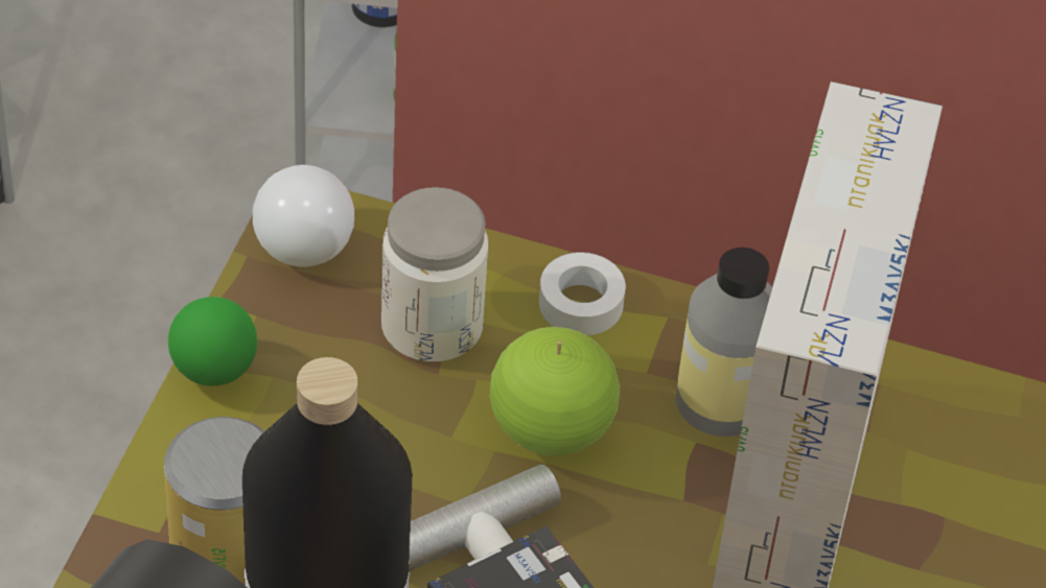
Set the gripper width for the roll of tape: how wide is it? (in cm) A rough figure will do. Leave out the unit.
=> 5
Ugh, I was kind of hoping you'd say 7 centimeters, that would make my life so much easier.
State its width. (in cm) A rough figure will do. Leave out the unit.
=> 5
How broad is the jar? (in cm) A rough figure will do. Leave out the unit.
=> 6
